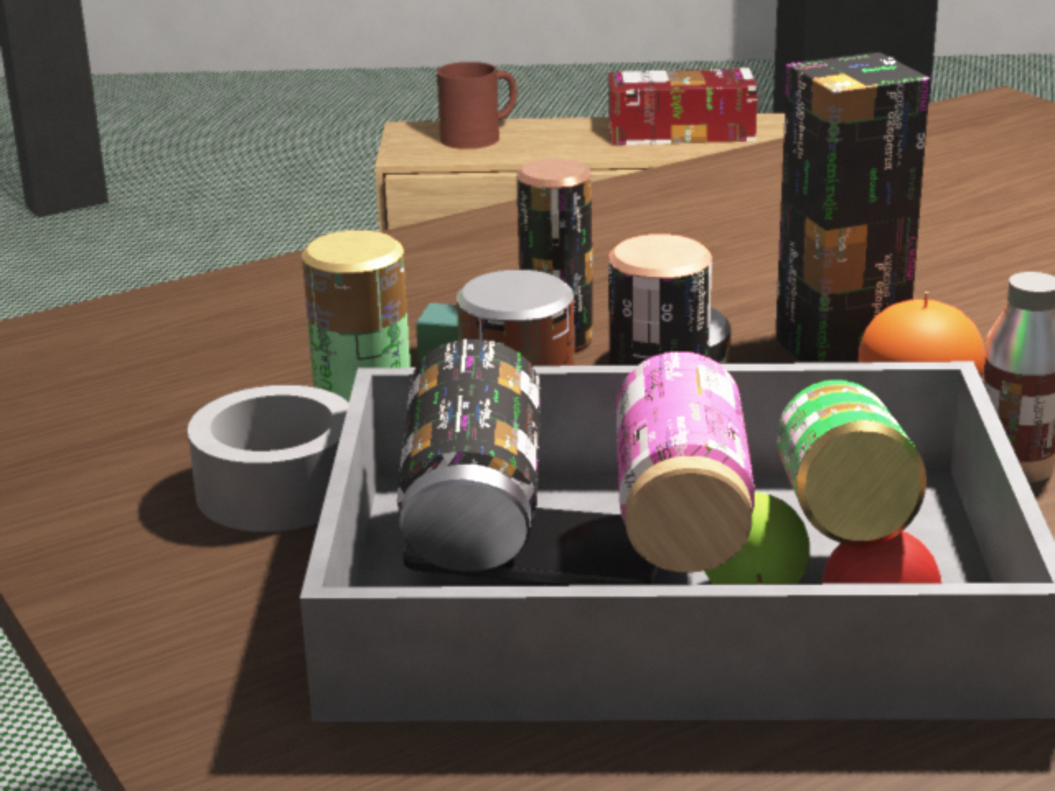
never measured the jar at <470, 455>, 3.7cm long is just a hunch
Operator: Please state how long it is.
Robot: Approx. 13.5cm.
